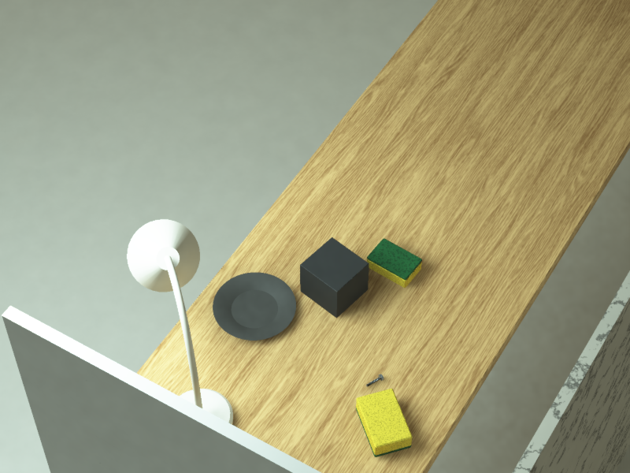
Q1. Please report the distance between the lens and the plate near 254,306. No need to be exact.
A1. 262 cm

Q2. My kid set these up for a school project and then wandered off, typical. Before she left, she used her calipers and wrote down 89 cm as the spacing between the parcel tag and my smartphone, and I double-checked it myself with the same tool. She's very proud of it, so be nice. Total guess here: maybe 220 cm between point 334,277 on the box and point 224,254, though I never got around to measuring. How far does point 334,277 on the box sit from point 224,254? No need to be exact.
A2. 126 cm

